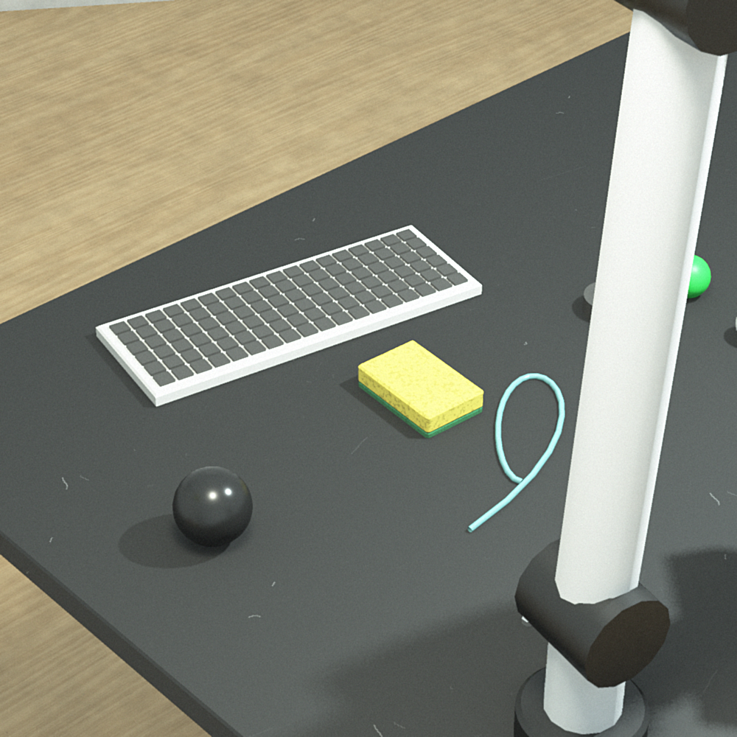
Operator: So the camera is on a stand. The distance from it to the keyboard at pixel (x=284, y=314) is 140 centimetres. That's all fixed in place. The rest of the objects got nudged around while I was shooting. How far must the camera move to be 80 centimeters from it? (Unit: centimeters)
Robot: 60
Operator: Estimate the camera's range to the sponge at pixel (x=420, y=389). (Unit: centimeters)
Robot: 131.7
